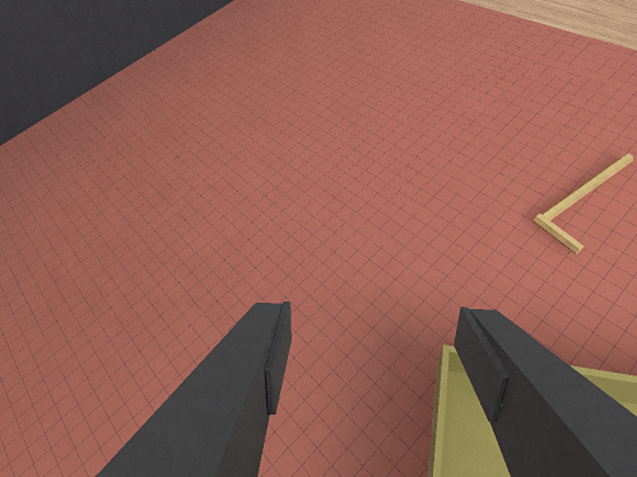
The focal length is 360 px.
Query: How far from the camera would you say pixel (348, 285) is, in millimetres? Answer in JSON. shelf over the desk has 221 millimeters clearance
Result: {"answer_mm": 230}
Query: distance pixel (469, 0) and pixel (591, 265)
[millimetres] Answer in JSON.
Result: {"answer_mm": 2407}
